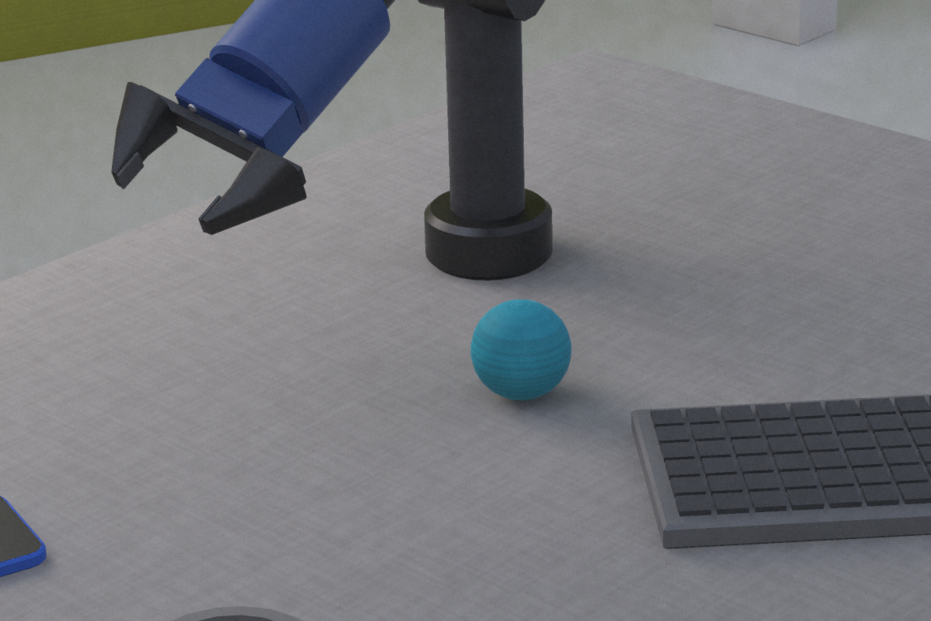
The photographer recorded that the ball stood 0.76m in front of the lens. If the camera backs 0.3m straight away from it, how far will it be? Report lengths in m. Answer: 1.06
